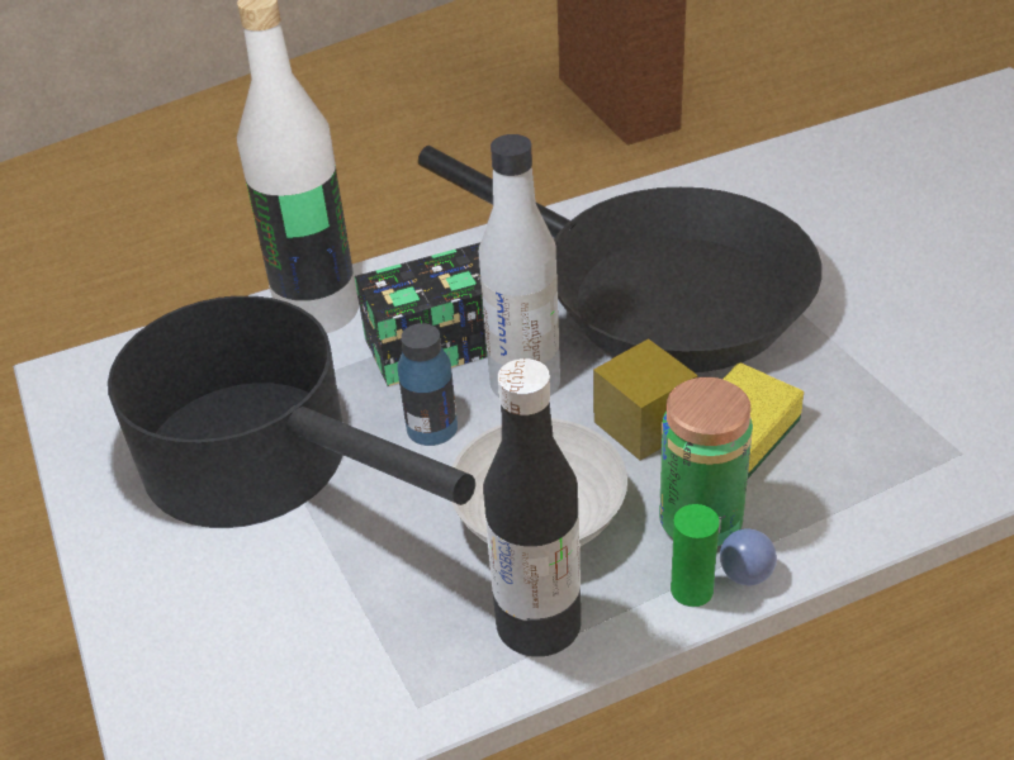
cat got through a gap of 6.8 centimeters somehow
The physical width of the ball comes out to 3.8 centimeters.
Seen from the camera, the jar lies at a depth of 86.6 centimeters.
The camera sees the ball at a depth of 88.3 centimeters.
